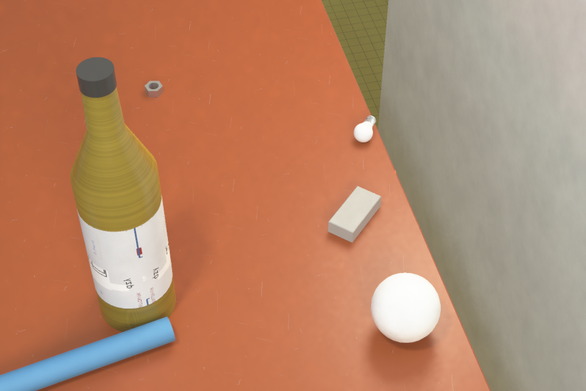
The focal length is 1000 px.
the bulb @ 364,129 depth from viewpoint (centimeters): 115
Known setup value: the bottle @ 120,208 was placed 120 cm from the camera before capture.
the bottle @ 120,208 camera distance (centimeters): 120
